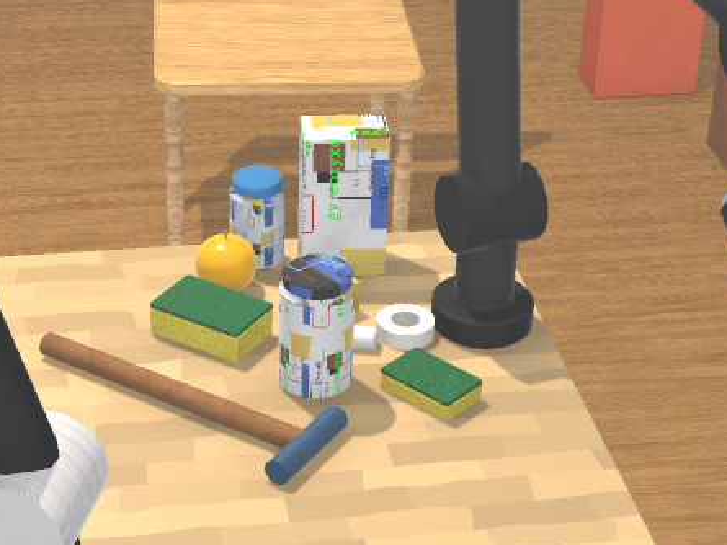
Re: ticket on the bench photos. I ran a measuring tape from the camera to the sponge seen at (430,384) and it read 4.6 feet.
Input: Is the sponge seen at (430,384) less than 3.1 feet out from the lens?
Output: no
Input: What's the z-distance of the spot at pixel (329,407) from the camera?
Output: 4.5 feet
